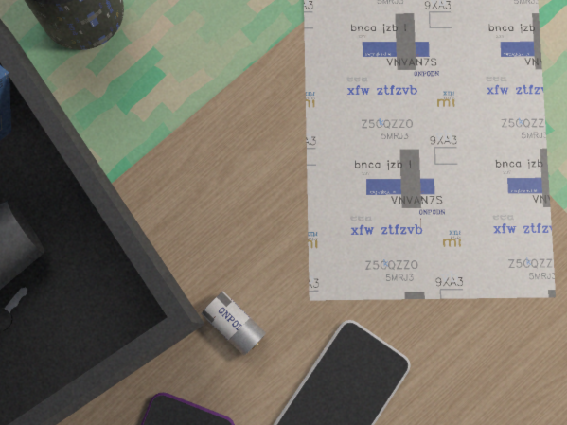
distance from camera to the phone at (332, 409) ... 71.5 cm.
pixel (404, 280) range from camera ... 74 cm.
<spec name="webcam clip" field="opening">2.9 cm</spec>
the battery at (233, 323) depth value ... 70.3 cm.
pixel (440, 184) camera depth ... 75.2 cm.
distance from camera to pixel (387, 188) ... 75 cm.
